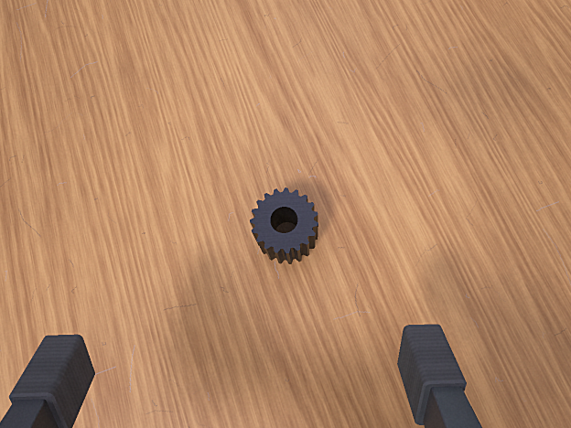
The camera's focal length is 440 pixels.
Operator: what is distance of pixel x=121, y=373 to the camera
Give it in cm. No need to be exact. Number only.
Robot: 17
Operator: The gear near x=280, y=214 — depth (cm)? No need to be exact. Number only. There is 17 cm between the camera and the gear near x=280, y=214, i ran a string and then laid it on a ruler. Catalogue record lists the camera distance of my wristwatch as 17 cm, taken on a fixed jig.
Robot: 17
